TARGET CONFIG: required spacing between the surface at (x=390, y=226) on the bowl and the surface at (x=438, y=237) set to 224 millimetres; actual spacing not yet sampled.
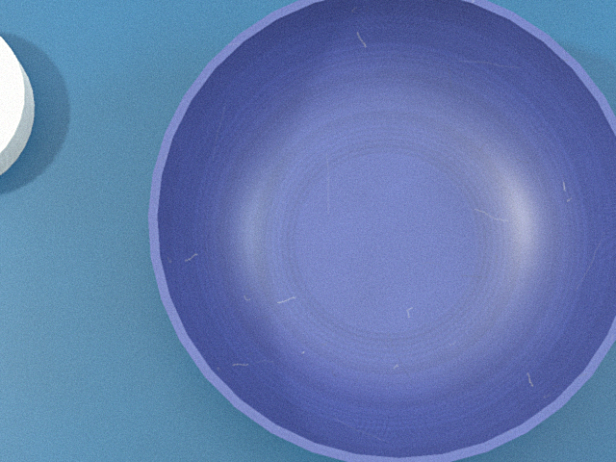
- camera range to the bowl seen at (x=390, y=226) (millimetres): 484
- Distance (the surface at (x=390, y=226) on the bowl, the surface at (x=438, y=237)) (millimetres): 18
